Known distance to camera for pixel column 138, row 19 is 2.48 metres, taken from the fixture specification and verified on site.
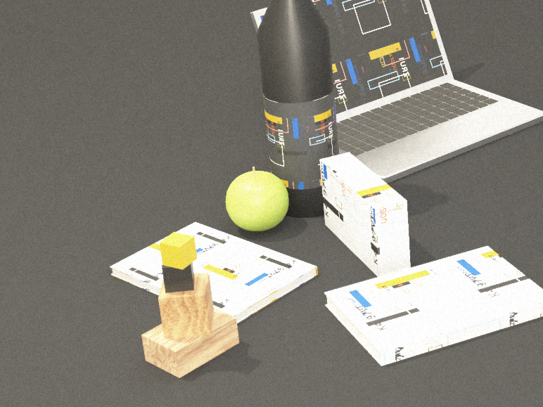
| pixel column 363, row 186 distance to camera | 1.52 metres |
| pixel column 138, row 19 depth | 2.48 metres |
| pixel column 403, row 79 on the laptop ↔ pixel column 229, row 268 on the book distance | 0.56 metres |
